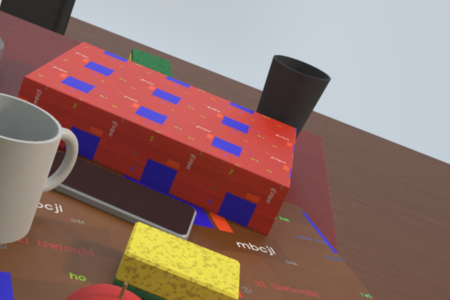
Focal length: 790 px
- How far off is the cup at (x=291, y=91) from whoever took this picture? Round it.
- That's 94 cm.
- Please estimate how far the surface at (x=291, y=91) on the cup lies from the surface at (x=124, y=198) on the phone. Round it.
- They're about 32 cm apart.
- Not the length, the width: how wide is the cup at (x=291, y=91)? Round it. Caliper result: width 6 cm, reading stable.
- According to the information above, 6 cm.
